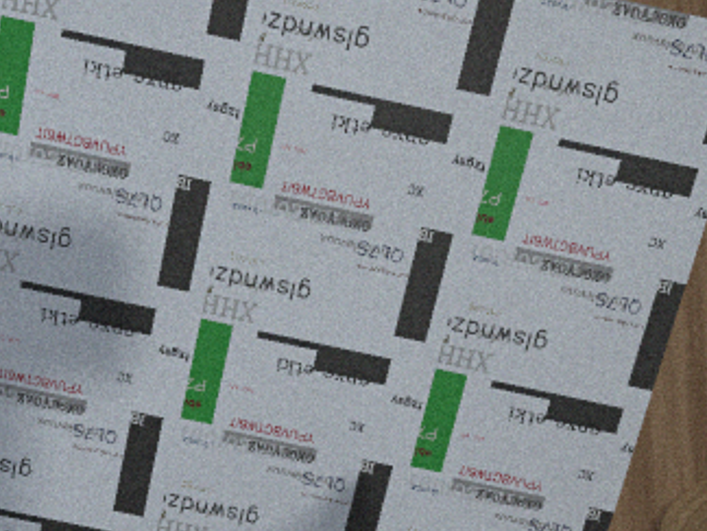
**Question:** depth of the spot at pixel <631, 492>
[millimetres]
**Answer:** 240 mm.

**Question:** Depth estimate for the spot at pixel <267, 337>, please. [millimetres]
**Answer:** 224 mm.

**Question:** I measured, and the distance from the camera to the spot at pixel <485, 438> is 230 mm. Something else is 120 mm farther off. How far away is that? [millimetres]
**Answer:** 350 mm.

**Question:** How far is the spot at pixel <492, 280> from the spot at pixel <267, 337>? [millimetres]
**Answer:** 59 mm.

